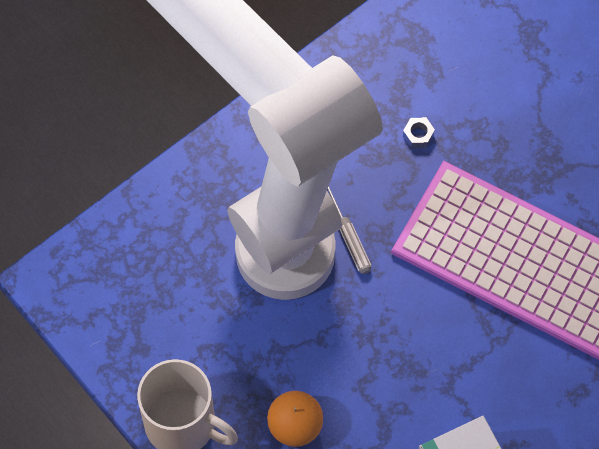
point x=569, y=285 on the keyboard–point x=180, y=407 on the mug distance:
1.5 ft
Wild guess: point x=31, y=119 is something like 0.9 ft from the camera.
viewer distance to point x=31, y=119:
11 ft
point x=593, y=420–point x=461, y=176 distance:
1.1 ft
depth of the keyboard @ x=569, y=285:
7.8 ft
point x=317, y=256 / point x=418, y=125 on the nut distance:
0.7 ft
